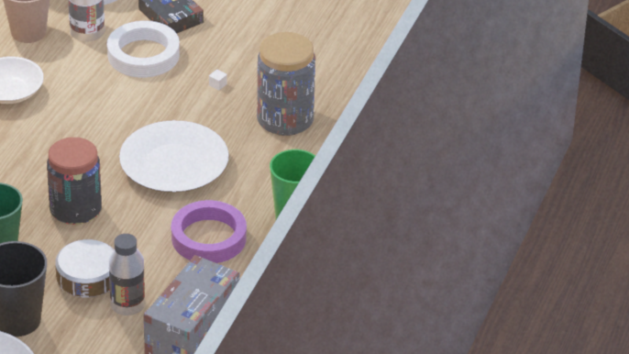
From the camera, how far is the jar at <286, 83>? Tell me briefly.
The jar at <286, 83> sits 3.41 m from the camera.

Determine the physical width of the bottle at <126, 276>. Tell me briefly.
The width across the bottle at <126, 276> works out to 0.04 m.

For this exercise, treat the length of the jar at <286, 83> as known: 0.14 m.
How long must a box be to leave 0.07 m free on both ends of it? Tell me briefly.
That would be 0.28 m.

